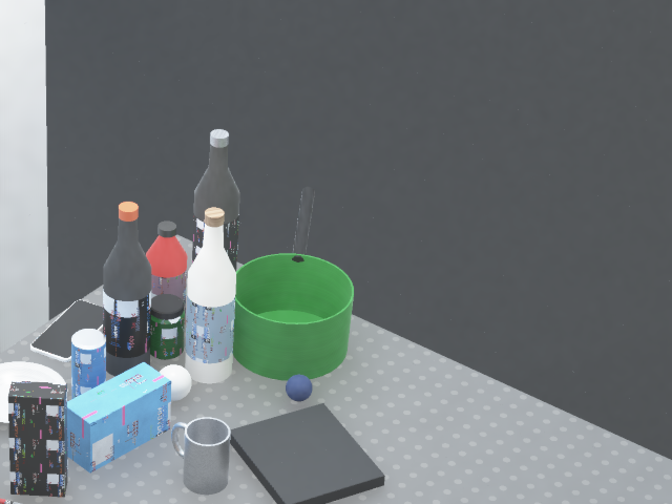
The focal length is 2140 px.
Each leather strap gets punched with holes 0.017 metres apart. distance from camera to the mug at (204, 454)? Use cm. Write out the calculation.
Physical size: about 11.2 cm
Endpoints: (201, 418), (201, 494)
Size in pixels = 494 - 418 = 76 px
Distance = focal length * physical size / size in pixels = 2140 * 11.2 / 76 = 315.4 cm
